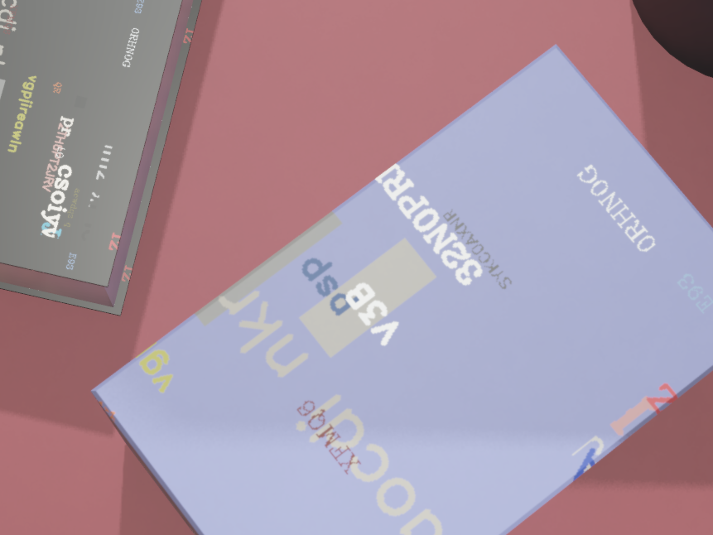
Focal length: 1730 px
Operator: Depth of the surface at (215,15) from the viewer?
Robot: 42.5 cm
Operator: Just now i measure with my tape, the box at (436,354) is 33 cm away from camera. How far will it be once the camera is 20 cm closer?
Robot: 13 cm
